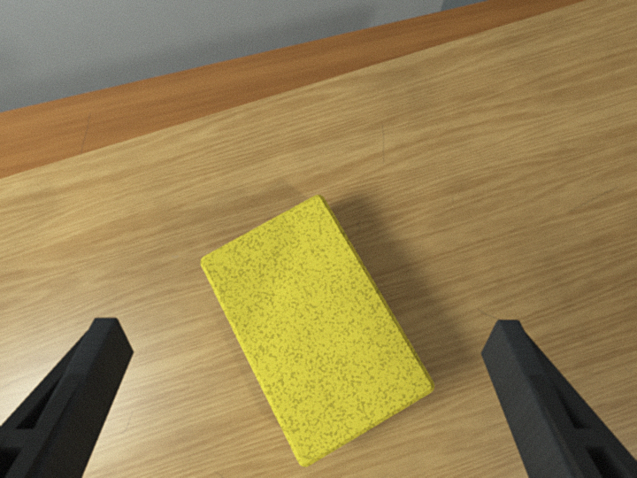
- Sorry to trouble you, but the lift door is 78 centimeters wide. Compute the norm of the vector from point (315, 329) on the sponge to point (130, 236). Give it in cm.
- about 12.4 centimetres
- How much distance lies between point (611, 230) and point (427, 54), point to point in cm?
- about 14.7 centimetres
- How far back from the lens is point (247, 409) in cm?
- about 20.1 centimetres
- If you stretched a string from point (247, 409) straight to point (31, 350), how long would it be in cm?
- about 12.4 centimetres
